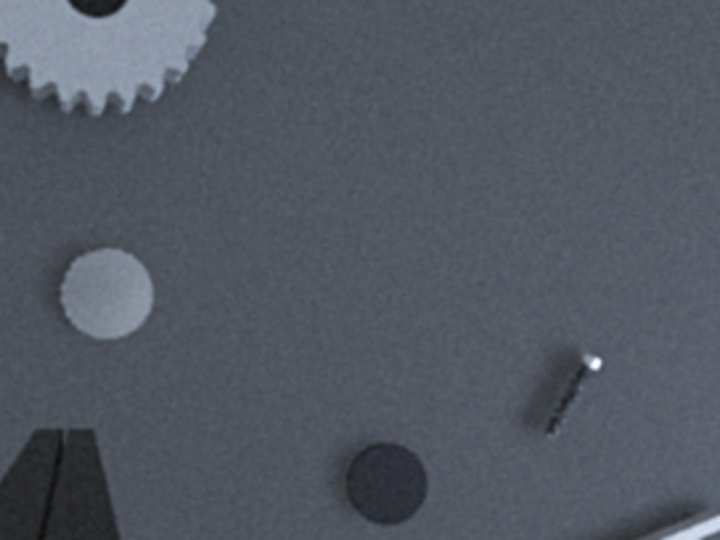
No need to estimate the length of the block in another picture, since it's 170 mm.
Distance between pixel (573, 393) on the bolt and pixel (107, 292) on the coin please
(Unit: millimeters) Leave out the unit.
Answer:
108
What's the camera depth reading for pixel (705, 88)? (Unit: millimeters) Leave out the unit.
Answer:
294
